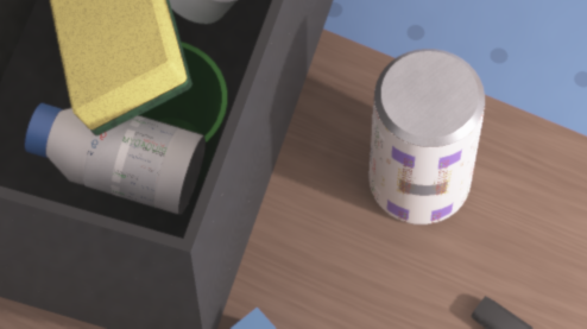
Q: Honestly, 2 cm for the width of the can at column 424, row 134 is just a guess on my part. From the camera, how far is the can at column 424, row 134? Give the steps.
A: True size: about 6.3 cm
Edges: (372, 133), (477, 140)
Size in pixels = sqrt((477 - 372)^2 + (140 - 133)^2) = 105 px
Focal length: about 1800 px
Depth = focal length * true size / size in pixels = 1800 * 6.3 / 105 = 108.0 cm
